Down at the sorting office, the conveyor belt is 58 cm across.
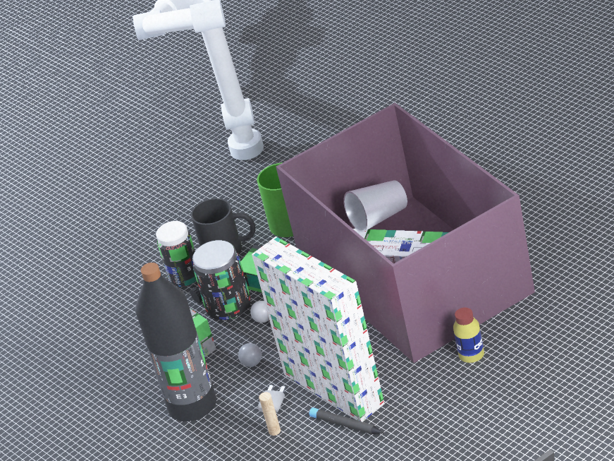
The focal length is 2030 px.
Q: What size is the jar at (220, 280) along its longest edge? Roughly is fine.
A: 14 cm
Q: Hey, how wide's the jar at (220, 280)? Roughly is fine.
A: 8 cm
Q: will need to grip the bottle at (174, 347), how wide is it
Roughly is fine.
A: 9 cm
